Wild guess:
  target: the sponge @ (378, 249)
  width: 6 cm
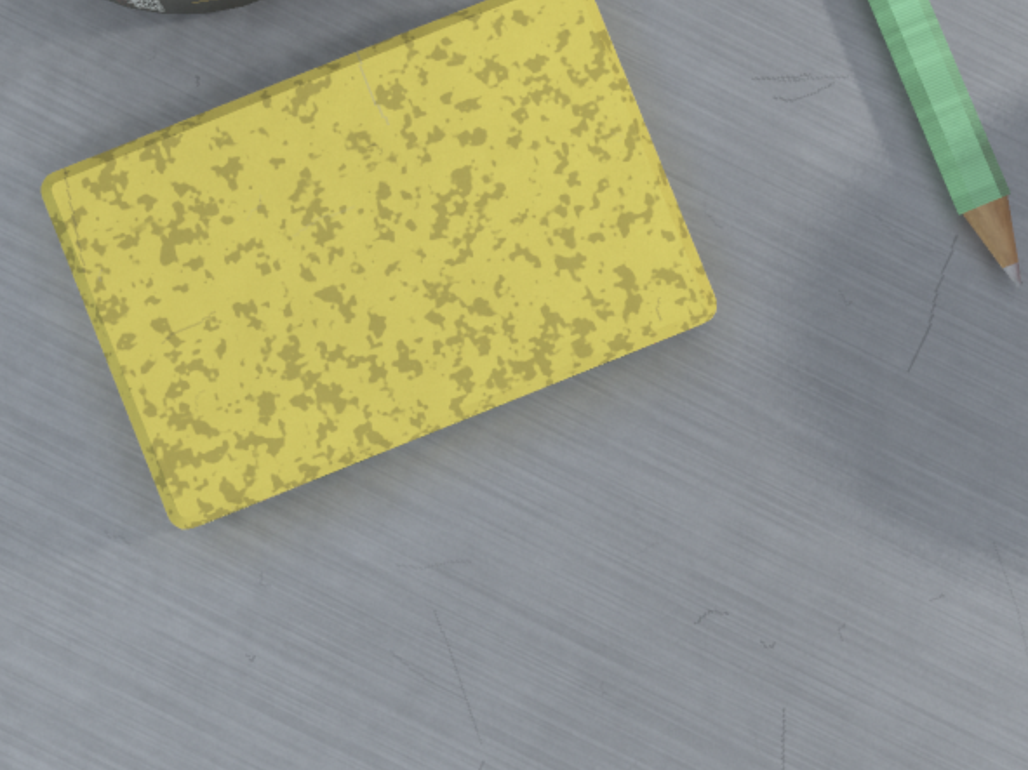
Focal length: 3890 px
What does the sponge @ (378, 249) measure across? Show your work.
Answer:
Depth ≈ 65.5 cm
Edge pixels: (307, 72), (448, 424)
Apparent size = √((448 - 307)² + (424 - 72)²) = 379 px
Real size = depth · apparent size / focal length = 65.5 · 379 / 3890 = 6.4 cm
